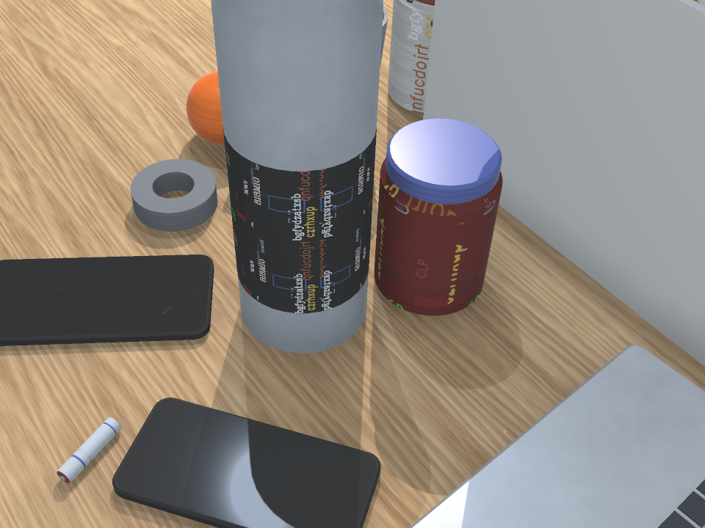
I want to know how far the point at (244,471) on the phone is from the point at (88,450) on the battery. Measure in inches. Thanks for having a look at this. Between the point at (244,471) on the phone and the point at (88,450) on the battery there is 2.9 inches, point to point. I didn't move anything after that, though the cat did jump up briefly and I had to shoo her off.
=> 2.9 inches.
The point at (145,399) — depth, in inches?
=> 17 inches.
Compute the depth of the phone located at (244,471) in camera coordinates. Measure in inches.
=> 15.6 inches.
